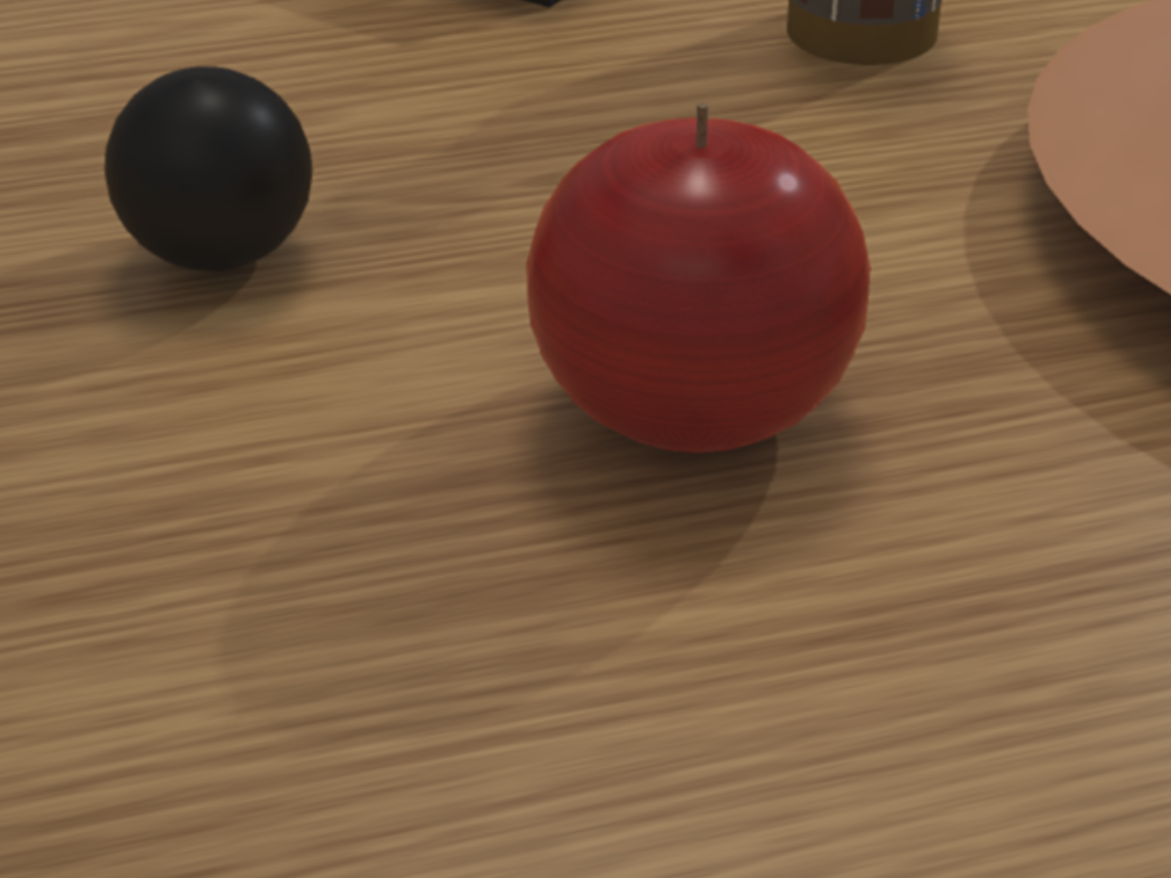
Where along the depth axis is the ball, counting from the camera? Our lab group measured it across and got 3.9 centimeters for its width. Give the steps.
Actual size ≈ 3.9 cm, as given
Edges: (105, 168), (311, 168)
Size in pixels = 311 − 105 = 206 px
Focal length ≈ 1750 px
Depth = focal length × actual size ÷ size in pixels = 1750 × 3.9 ÷ 206 = 33.1 cm
